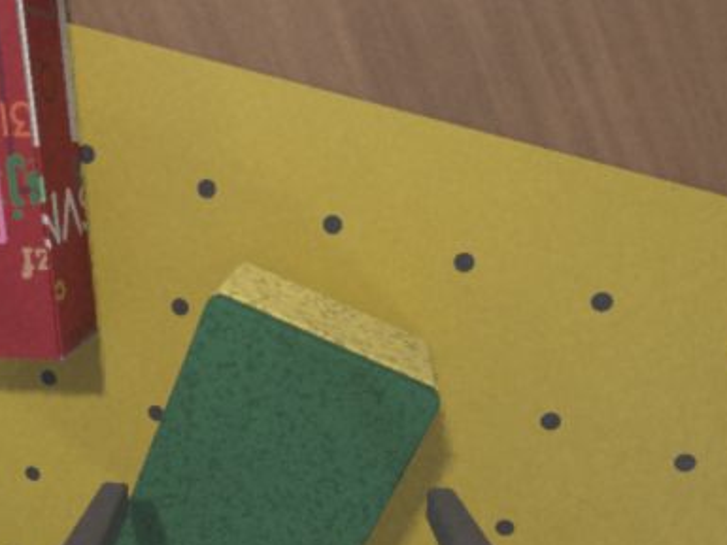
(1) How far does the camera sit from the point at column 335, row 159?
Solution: 183 millimeters.
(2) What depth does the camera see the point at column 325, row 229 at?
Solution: 188 millimeters.
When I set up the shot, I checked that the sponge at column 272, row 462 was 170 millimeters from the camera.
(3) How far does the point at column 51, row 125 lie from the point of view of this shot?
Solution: 171 millimeters.
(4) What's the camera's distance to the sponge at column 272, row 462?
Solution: 170 millimeters.
